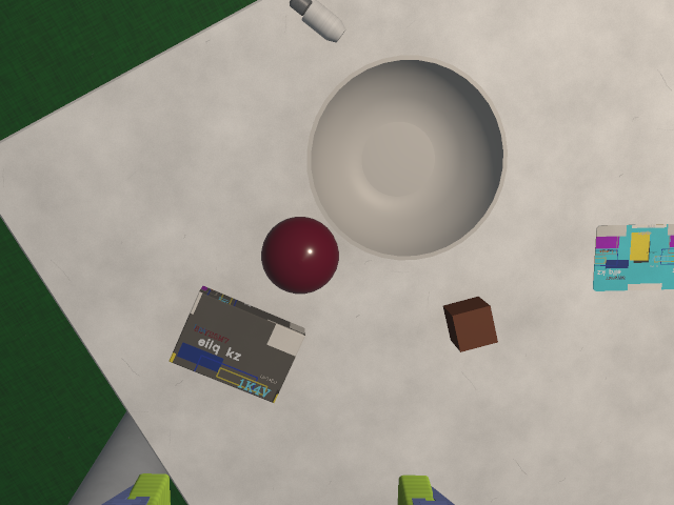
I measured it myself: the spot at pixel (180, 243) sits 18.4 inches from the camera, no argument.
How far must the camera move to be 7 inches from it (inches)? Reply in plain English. Going by the figure you gave, it's 11.4 inches.
